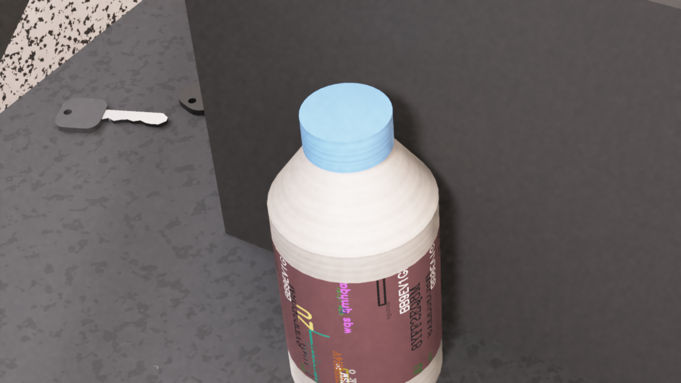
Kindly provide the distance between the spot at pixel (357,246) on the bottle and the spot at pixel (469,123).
5.7 cm
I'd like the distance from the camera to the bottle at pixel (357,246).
42.6 cm
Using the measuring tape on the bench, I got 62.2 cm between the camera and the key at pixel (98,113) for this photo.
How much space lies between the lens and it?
62.2 cm
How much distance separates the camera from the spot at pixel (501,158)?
44.3 cm
